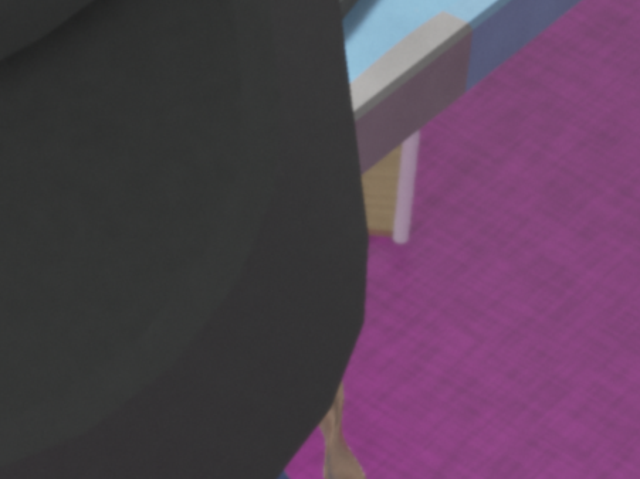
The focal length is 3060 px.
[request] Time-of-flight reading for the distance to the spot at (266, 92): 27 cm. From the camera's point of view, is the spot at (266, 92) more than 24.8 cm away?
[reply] yes
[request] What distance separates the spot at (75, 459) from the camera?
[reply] about 26.3 cm
